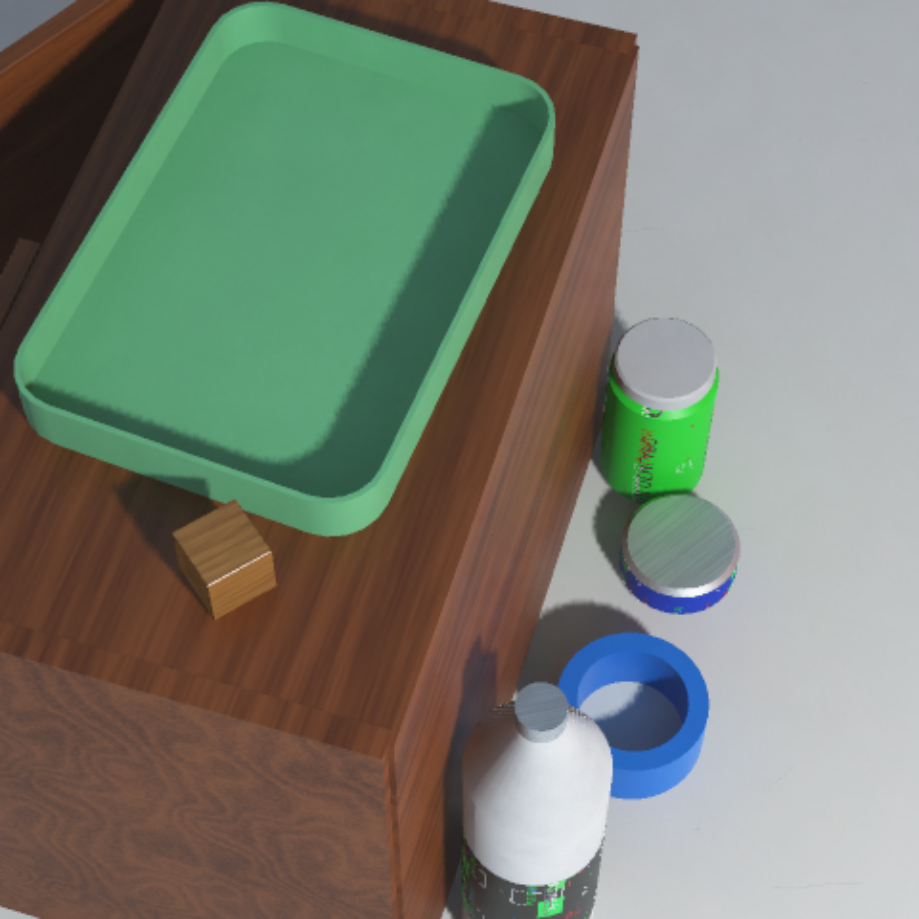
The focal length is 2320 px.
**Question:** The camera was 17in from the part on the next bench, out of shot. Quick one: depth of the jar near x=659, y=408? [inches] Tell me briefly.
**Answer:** I'd say 63.3in.

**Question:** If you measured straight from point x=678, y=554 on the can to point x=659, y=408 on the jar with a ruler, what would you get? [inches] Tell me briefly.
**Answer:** Roughly 4.5in.

